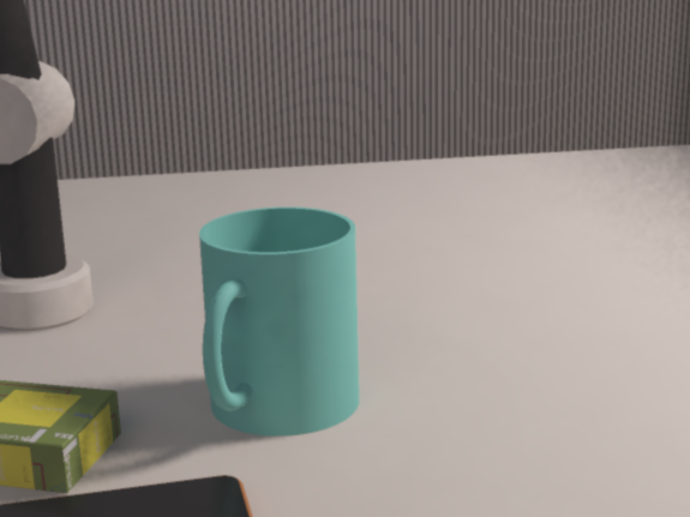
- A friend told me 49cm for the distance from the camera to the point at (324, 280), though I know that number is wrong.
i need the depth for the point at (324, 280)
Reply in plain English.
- 64.9cm, roughly.
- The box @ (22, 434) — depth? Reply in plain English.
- 61.6cm or so.
